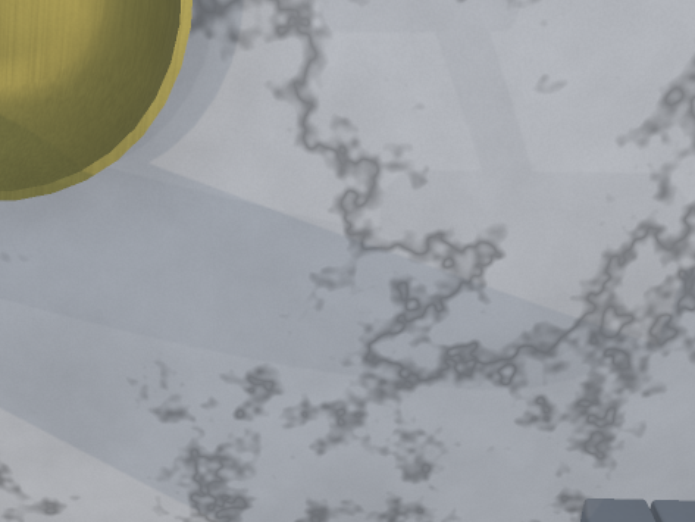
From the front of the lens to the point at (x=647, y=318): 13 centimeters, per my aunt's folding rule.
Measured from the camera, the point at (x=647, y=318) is 13 centimeters away.
